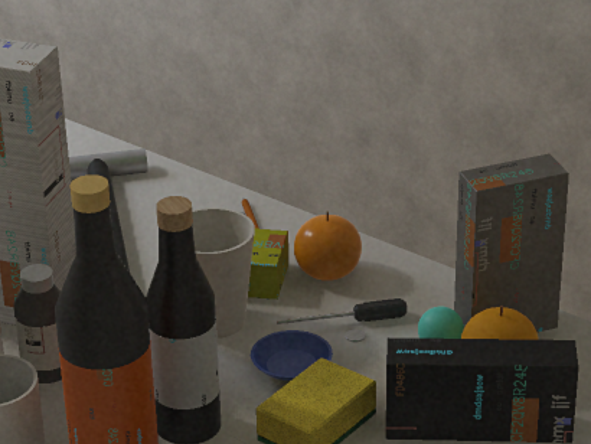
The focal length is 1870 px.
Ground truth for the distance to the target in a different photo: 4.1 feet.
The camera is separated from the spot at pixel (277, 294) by 6.1 feet.
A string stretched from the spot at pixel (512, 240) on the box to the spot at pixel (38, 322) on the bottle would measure 1.4 feet.
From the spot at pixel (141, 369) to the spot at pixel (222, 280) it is 0.8 feet.
